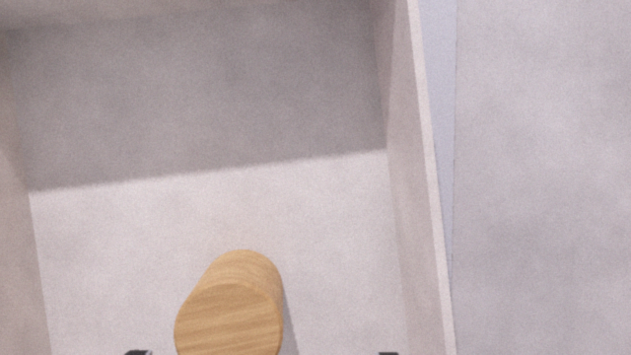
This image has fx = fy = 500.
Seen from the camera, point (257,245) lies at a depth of 22.3 cm.
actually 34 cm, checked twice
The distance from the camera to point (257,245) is 34 cm.
